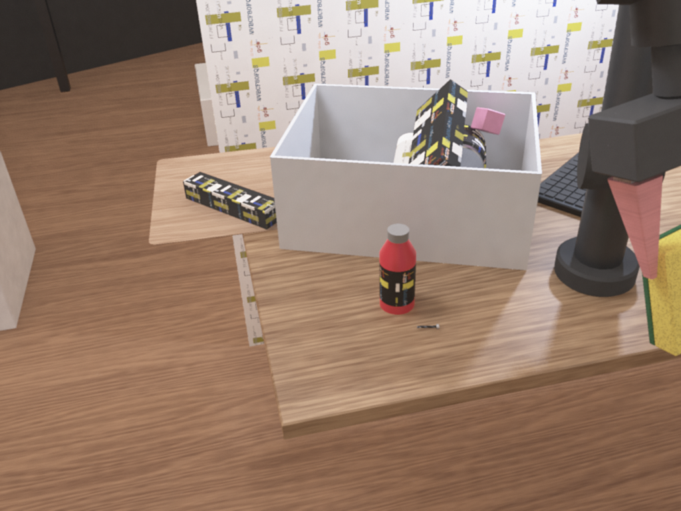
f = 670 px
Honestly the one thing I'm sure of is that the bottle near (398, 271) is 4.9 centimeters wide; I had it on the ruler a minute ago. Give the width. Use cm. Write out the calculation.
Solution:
Actual size ≈ 4.9 cm (from the question)
Answer: 4.9 cm
